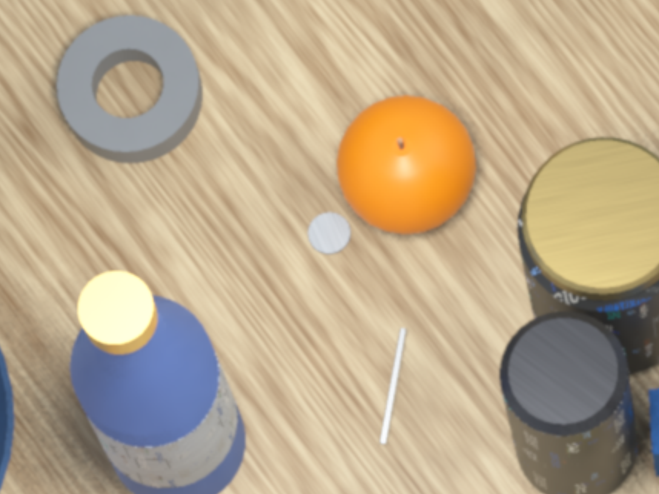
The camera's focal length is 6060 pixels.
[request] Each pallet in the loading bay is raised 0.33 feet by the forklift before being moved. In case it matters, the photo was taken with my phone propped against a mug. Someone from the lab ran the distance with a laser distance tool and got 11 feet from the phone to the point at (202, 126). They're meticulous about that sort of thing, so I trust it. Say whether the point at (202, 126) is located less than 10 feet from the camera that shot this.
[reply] no
